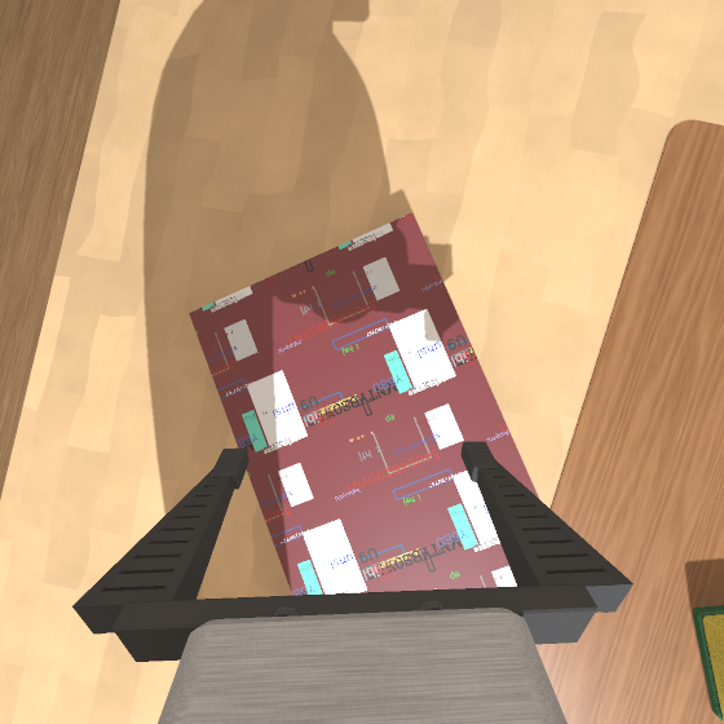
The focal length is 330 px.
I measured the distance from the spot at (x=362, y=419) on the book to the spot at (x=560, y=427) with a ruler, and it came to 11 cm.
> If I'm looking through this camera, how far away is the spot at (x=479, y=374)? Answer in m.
0.164
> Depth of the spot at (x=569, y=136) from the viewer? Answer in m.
0.188
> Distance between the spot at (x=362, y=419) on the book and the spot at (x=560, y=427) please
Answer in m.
0.11
